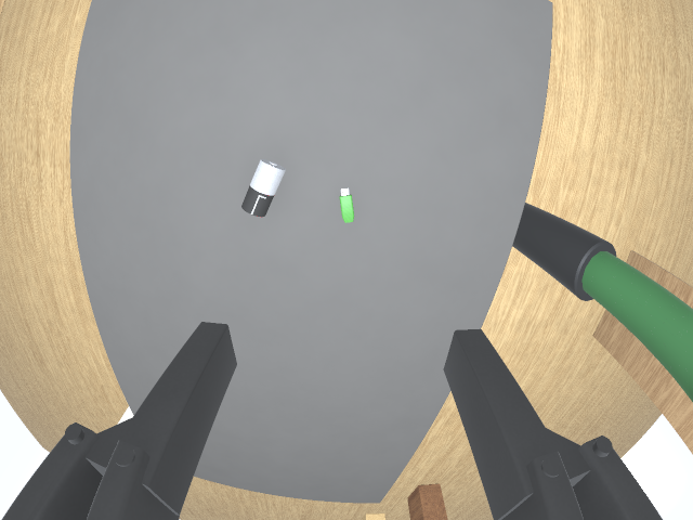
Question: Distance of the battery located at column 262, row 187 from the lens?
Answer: ~10.1 inches

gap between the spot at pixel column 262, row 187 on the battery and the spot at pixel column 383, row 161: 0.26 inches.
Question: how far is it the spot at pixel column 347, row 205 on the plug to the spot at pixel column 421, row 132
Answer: ~4 inches

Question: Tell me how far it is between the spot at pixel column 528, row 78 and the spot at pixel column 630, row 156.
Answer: ~48.3 inches

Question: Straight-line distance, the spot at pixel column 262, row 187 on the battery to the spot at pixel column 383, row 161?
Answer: It looks closer to 4.6 inches, so I'd double-check that 0.26 inches.

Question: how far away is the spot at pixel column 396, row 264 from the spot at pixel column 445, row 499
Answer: ~106.7 inches

